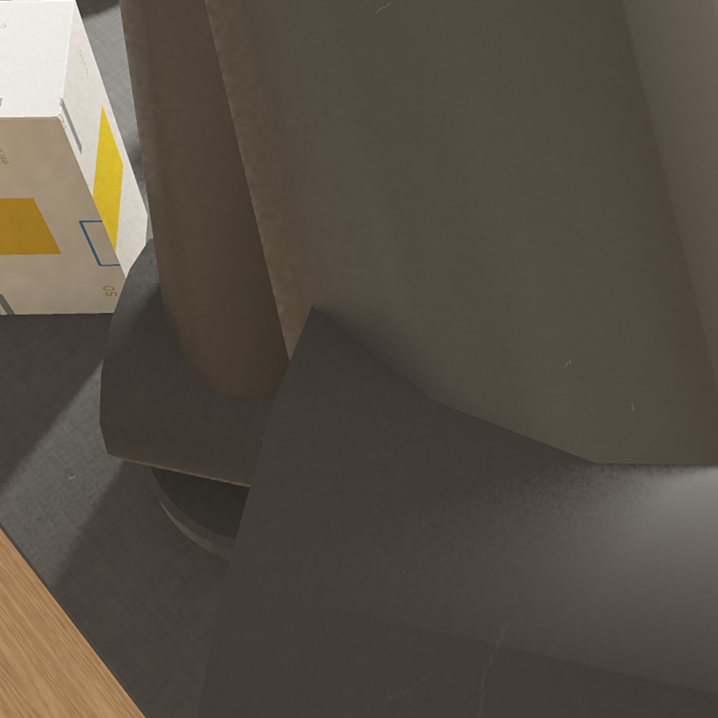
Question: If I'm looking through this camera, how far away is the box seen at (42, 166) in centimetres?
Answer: 45.1 cm

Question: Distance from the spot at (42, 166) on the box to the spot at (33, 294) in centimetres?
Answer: 12.2 cm

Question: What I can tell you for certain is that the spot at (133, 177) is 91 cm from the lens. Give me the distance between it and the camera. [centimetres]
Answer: 91 cm

